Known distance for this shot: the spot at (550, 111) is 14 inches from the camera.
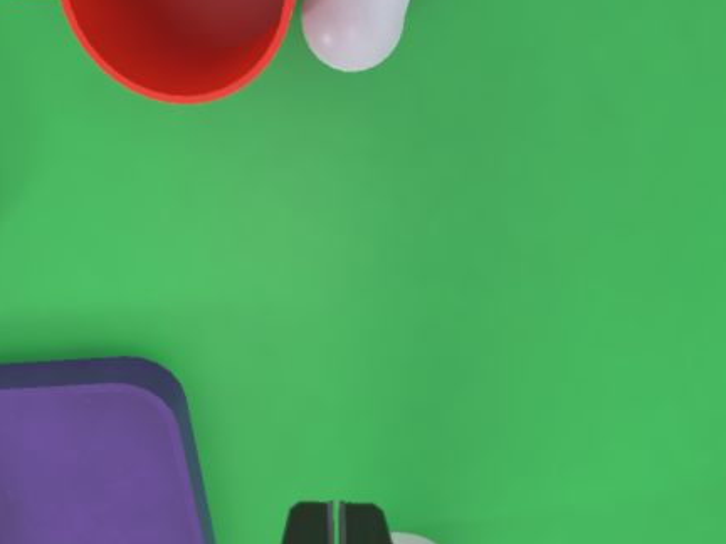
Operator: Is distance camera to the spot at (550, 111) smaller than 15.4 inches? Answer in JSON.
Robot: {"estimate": true}
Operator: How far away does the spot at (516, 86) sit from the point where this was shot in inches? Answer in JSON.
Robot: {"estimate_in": 13.8}
